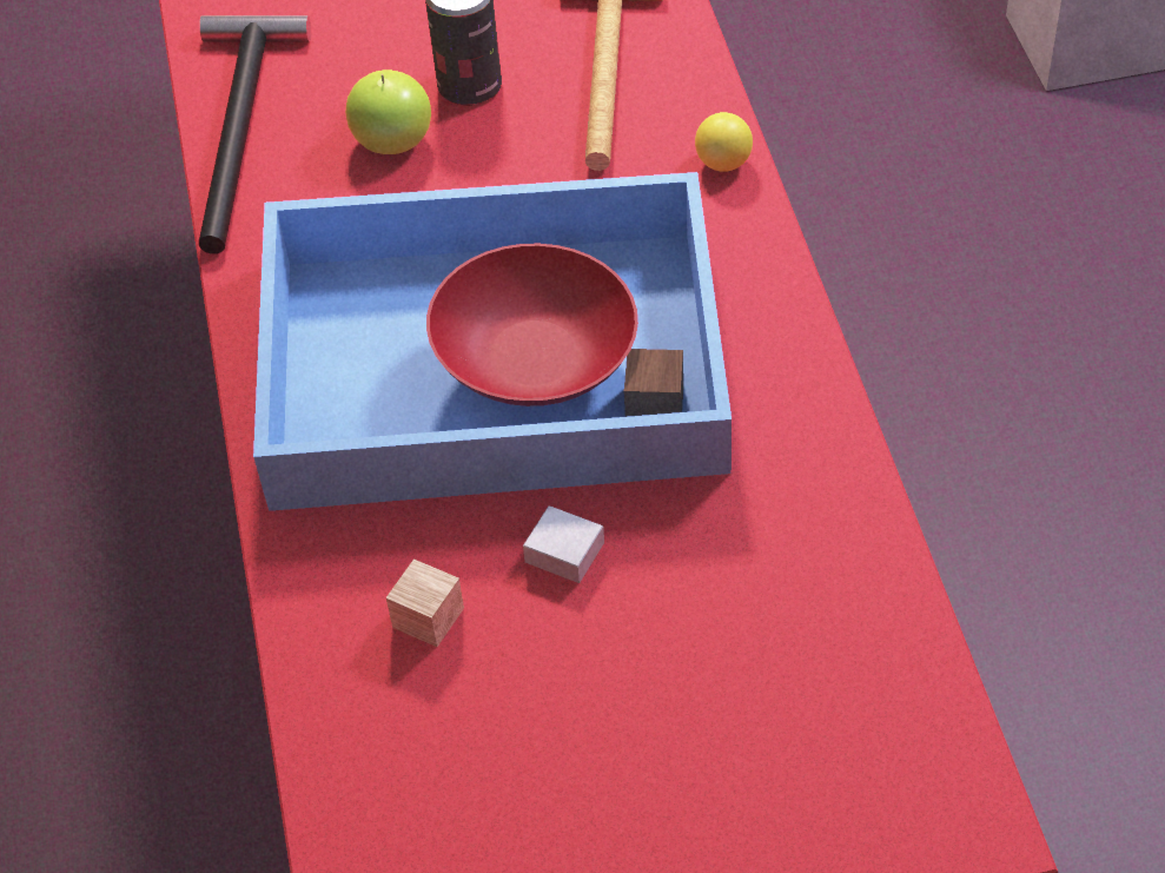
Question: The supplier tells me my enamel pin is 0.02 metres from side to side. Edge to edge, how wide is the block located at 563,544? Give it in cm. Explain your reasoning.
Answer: Depth ≈ 171.7 cm
Opposite edges: (532, 532), (595, 556)
Apparent span = √((595 − 532)² + (556 − 532)²) = 67 px
Focal length ≈ 2050 px
True span = depth × apparent span / focal length = 171.7 × 67 / 2050 = 5.6 cm
